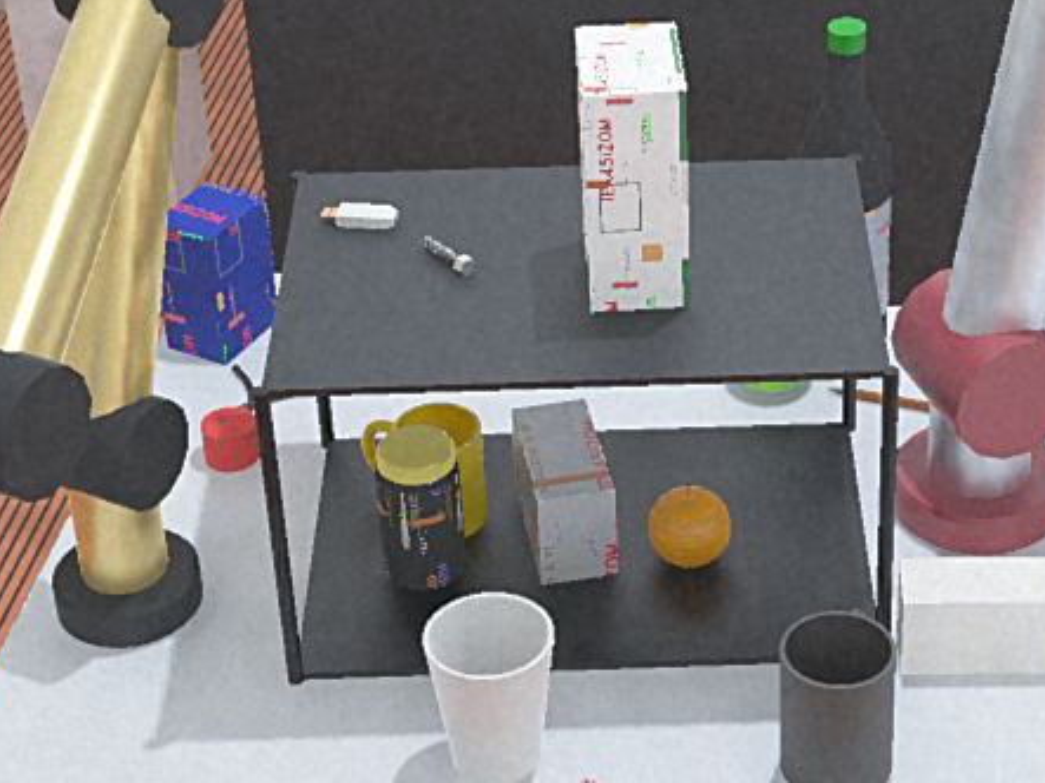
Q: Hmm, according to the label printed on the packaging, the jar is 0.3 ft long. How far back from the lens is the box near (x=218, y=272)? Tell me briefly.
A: Depth: 5.3 ft.
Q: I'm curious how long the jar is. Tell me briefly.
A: I'll go with the given 0.3 ft.
